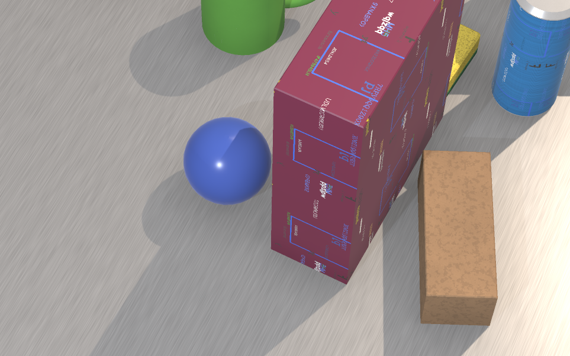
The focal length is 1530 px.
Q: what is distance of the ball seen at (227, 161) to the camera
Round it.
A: Looks like 113 cm.
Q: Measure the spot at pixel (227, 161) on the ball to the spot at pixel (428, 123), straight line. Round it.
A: The distance is about 16 cm.
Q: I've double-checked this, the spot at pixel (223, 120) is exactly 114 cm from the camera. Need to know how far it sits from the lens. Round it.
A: Based on your figure, 114 cm.
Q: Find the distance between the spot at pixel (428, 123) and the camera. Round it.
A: The camera is 117 cm from the spot at pixel (428, 123).
